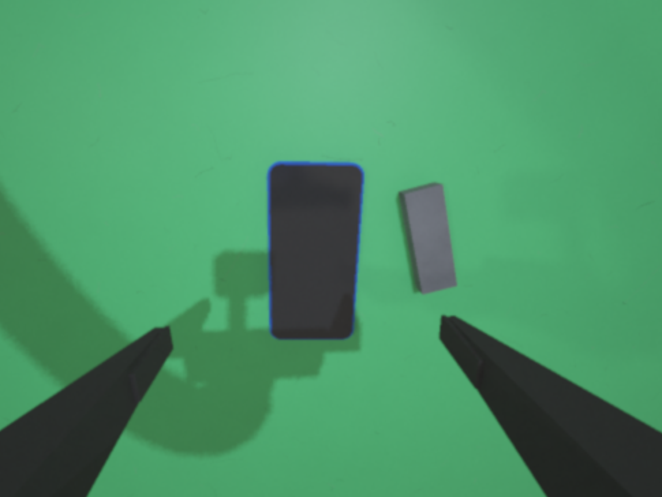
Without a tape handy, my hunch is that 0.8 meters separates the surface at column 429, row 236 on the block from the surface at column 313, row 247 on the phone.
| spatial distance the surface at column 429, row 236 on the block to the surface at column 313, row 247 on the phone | 0.09 meters |
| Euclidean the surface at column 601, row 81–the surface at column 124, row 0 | 0.34 meters |
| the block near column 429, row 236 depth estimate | 0.24 meters |
